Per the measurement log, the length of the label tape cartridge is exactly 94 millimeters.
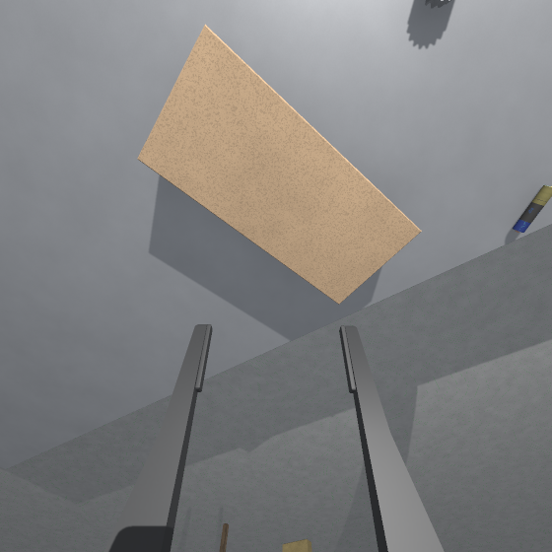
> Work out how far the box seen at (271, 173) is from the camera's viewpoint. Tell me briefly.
Estimated at 207 millimeters.
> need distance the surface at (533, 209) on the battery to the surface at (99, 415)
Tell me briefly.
I'd say 626 millimeters.
